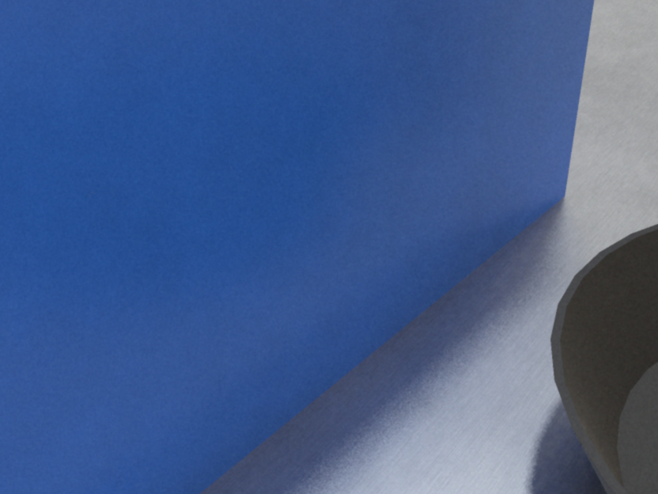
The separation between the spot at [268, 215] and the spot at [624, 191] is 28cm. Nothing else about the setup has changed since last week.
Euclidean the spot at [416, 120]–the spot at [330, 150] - 5cm
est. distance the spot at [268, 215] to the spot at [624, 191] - 28cm
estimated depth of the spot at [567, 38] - 42cm
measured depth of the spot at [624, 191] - 49cm
